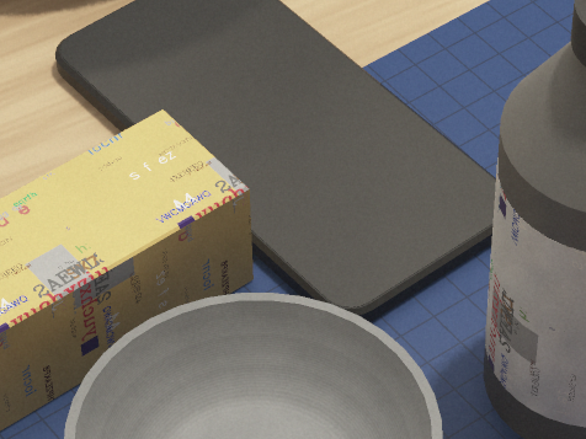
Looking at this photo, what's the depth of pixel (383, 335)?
The camera is 0.679 meters from pixel (383, 335).

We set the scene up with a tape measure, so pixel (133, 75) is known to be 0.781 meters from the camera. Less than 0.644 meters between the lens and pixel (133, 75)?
no

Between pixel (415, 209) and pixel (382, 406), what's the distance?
I get 0.084 meters.

